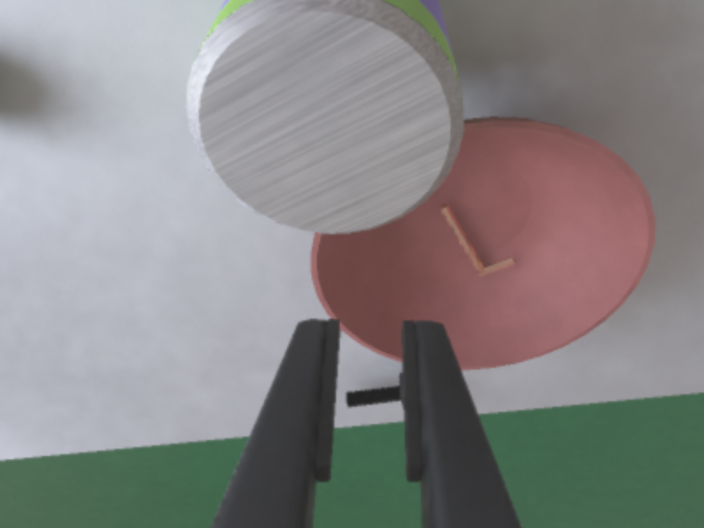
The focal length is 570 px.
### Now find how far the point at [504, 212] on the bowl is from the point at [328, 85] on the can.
Approx. 18.4 centimeters.

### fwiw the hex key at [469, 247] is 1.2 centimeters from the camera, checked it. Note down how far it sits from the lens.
I think there's been a mix-up: it looks like 31.1 centimeters, not 1.2 centimeters.

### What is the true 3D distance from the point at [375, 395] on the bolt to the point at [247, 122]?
Approx. 28.9 centimeters.

